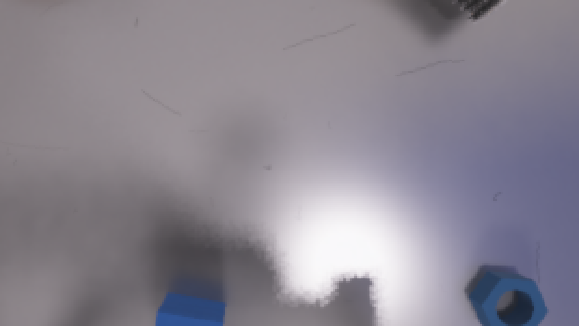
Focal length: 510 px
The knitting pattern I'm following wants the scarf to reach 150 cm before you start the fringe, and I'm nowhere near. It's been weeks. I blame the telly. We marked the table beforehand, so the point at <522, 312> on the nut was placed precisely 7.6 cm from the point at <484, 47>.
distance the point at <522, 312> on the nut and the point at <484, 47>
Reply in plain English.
That's given as 7.6 cm.
